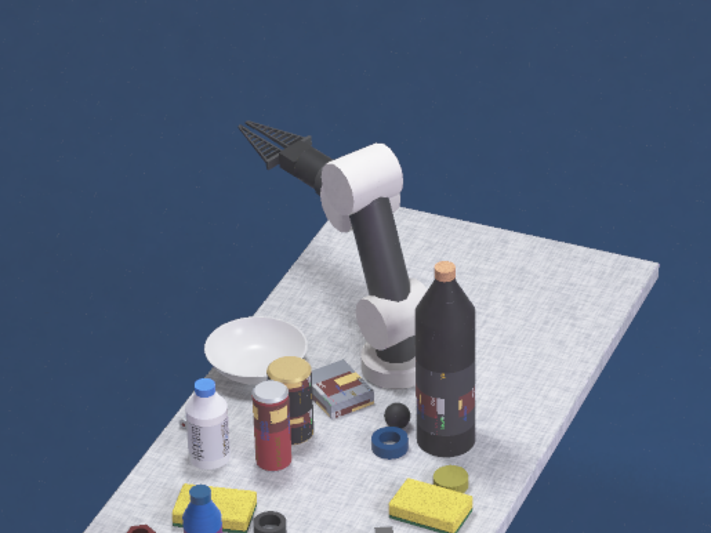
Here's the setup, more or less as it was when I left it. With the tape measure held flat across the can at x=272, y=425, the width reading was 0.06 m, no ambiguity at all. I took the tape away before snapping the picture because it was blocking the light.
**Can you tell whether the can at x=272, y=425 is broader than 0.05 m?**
yes

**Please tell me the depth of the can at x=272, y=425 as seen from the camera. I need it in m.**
4.93 m

